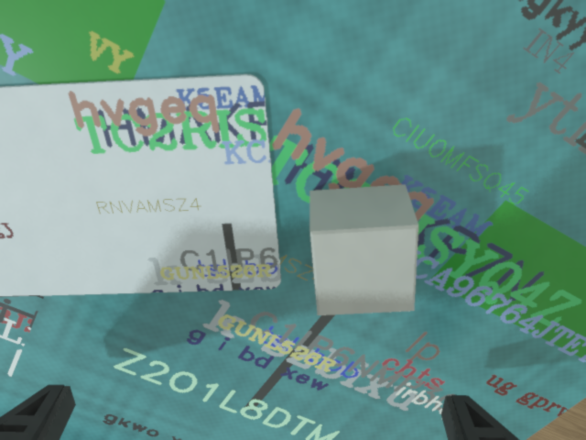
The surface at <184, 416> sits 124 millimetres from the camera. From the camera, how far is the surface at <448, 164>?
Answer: around 85 millimetres
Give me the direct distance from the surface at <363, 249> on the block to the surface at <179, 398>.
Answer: around 67 millimetres
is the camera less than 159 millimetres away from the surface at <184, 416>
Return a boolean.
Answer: true
